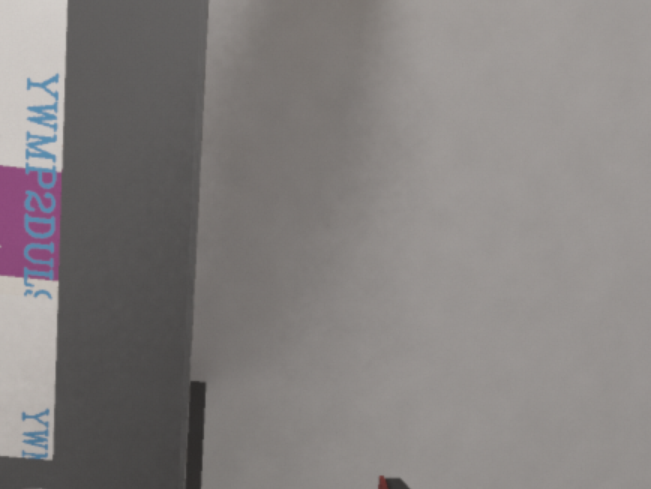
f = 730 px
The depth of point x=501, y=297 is 1.16 metres.
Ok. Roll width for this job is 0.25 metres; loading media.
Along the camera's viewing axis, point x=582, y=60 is 1.06 metres out.
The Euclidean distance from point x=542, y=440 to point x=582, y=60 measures 0.61 metres.
